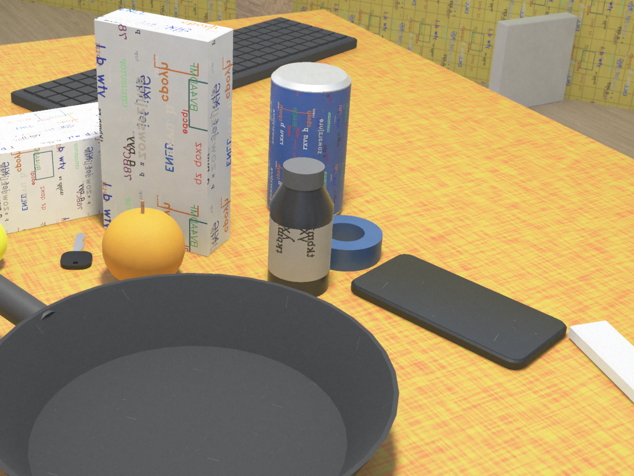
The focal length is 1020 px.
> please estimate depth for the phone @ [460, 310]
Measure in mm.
739
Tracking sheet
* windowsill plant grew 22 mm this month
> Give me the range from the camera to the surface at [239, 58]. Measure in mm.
1197
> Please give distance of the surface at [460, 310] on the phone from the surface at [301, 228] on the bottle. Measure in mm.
130
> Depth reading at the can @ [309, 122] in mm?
822
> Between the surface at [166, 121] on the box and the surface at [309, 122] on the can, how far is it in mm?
120
